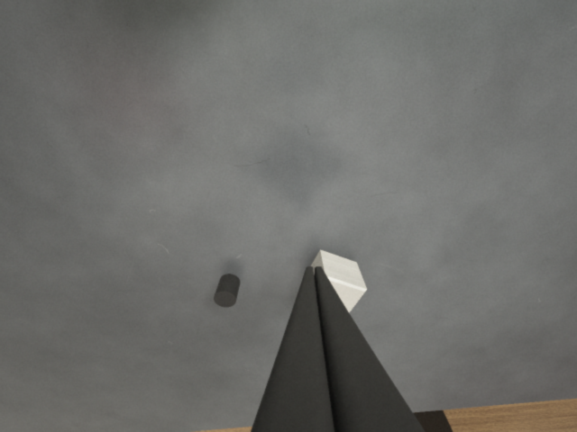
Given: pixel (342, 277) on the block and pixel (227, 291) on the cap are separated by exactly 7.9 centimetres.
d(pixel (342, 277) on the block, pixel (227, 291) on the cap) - 7.9 centimetres
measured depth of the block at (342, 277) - 15.9 centimetres
